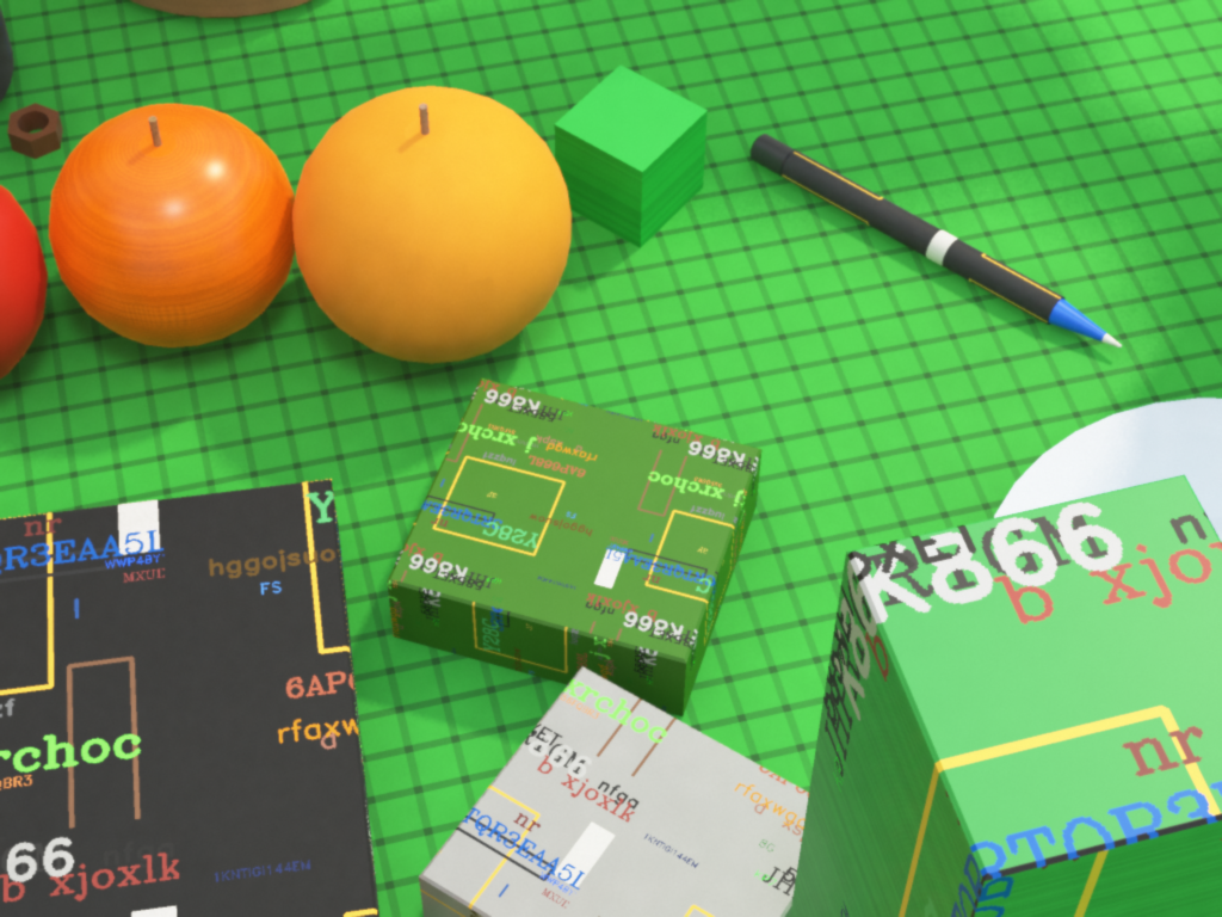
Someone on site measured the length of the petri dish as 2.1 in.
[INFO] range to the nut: 30.1 in
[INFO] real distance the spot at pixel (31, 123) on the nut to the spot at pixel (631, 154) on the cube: 8.2 in
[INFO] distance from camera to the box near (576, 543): 24.8 in
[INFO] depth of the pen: 28.7 in
